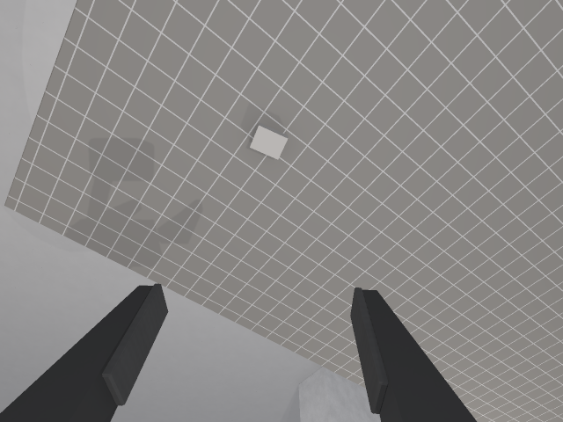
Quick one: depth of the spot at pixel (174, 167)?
Approximately 15 inches.

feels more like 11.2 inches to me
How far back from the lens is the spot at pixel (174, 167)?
Approximately 15 inches.

